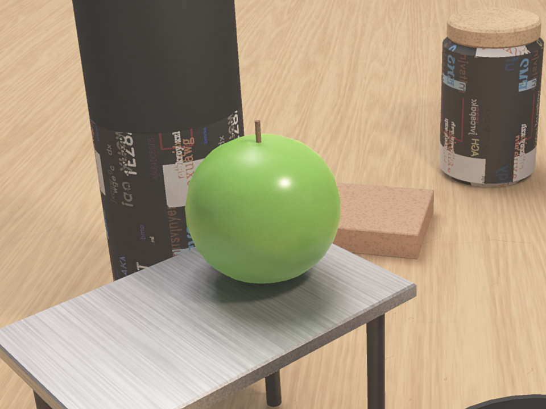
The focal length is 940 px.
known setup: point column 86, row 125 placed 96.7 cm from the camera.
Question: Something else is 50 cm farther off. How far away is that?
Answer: 146.7 cm

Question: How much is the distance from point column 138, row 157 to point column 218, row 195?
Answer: 11.6 cm

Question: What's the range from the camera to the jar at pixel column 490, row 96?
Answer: 74.1 cm

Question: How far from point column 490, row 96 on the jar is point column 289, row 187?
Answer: 38.2 cm

